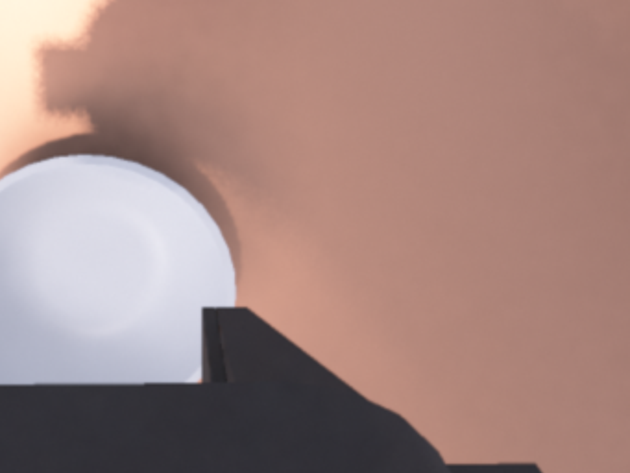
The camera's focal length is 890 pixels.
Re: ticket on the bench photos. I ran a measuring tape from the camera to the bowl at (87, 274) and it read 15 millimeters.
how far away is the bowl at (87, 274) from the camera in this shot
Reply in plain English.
About 320 millimeters, going by the photo. Is 15 millimeters a typo?
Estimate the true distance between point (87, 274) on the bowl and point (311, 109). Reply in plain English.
I'd say 101 millimeters.
